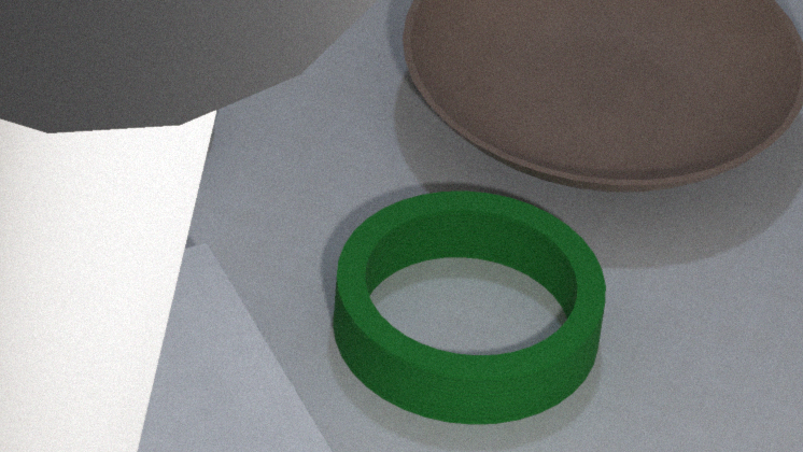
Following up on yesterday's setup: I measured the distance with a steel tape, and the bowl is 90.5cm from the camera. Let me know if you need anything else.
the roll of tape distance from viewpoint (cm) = 78.3
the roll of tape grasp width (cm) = 6.9
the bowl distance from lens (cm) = 90.5
